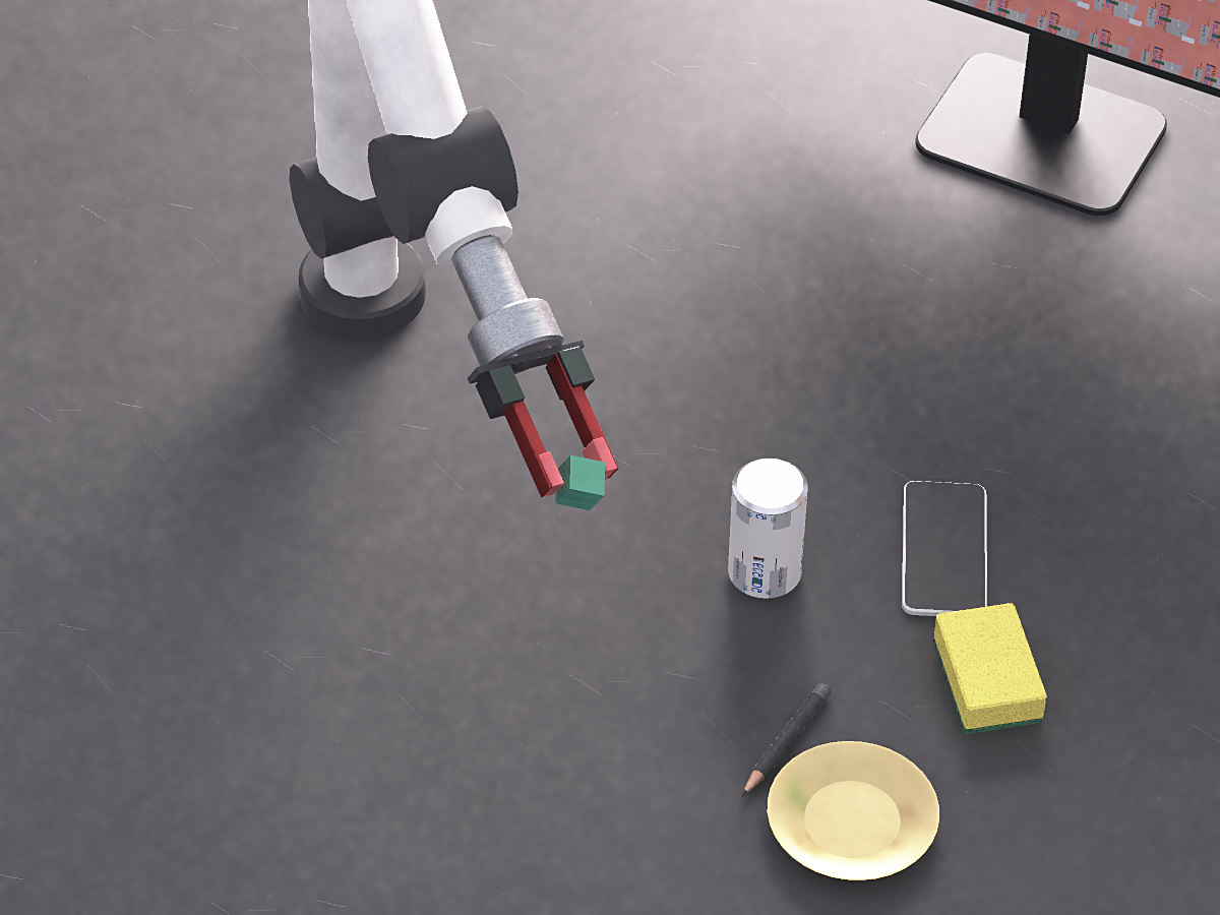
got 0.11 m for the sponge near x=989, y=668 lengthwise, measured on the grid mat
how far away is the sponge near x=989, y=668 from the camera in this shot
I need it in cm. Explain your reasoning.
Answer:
Physical span ≈ 11.0 cm (given)
Opposite edges: (970, 609), (1009, 727)
Span in pixels = √((1009 - 970)² + (727 - 609)²) = 124 px
Focal length ≈ 3570 px
Distance = focal length · physical span / span in pixels = 3570 · 11.0 / 124 = 316.7 cm
